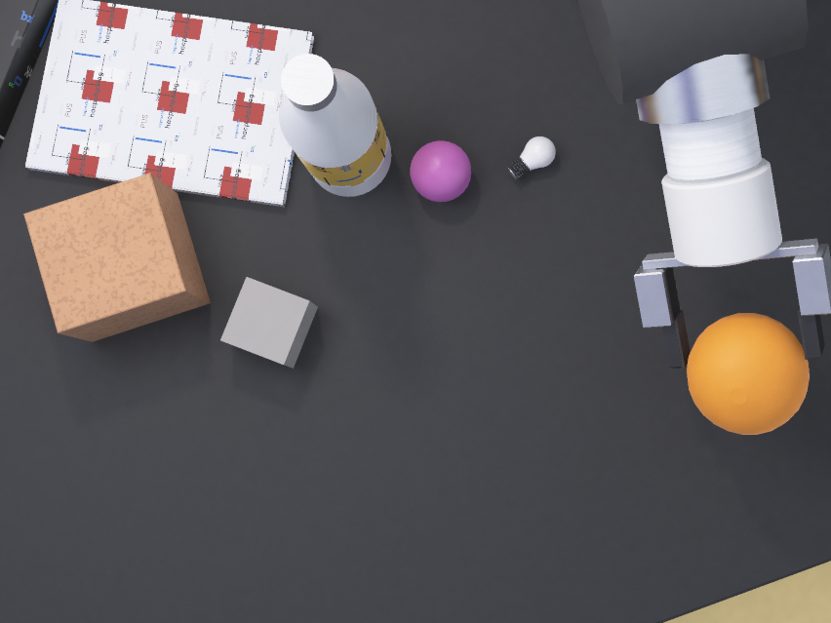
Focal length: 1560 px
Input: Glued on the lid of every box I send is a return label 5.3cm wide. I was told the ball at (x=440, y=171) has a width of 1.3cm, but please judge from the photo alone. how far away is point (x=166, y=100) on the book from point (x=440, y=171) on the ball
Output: About 20.6cm, straight-line.
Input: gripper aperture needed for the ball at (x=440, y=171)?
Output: About 4.2cm.
